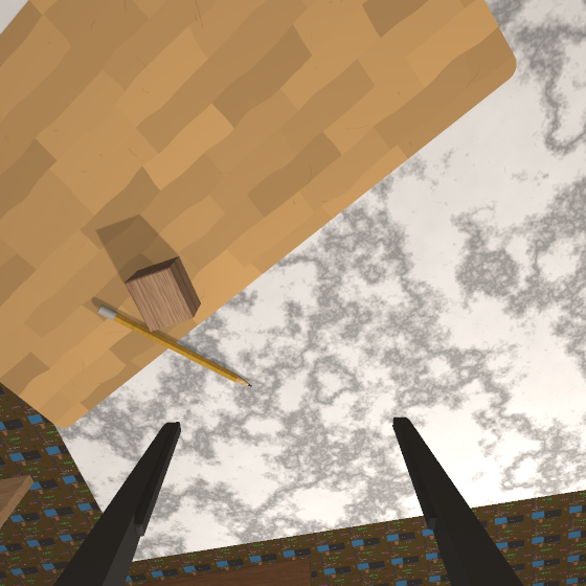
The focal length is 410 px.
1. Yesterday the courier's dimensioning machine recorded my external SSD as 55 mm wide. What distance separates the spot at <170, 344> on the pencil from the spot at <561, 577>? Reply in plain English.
roughly 2357 mm
